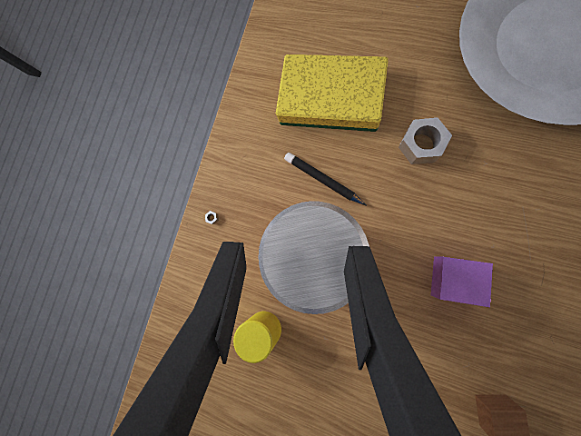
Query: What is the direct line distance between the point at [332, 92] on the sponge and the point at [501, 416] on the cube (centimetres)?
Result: 32.1 cm
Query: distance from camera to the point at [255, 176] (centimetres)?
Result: 30.6 cm
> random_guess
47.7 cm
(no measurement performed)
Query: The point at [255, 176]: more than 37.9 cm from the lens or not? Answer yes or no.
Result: No
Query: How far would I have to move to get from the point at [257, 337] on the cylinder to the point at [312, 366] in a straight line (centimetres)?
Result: 7.3 cm
